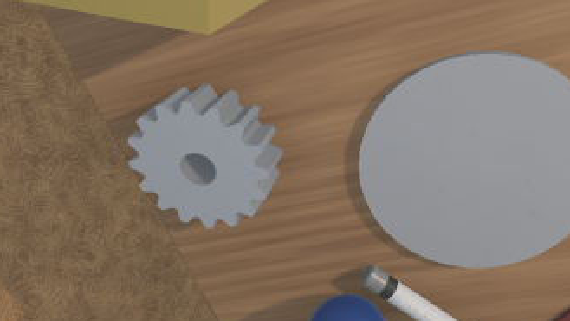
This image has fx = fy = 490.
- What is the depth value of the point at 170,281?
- 817 mm
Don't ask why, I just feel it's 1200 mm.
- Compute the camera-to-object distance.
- 817 mm
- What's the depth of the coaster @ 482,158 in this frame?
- 185 mm
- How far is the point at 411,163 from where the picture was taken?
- 195 mm
